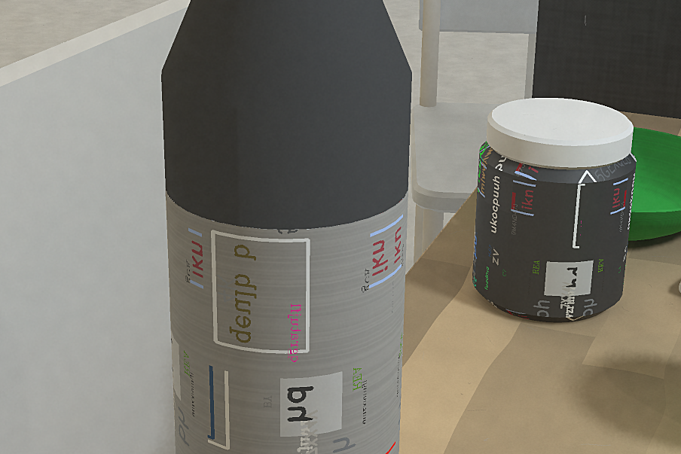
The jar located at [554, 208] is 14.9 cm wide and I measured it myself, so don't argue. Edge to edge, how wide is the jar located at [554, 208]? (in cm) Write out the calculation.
True size ≈ 14.9 cm, as given
There's nothing to calculate: the width is 14.9 cm.
